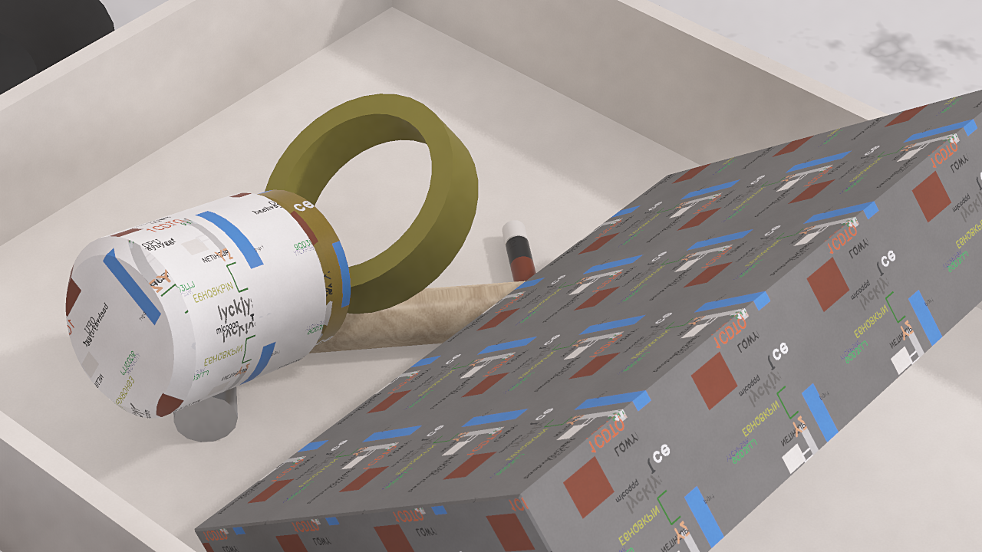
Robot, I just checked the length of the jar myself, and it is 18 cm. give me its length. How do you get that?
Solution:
Actual span = 18.0 cm (given)
Answer: 18.0 cm
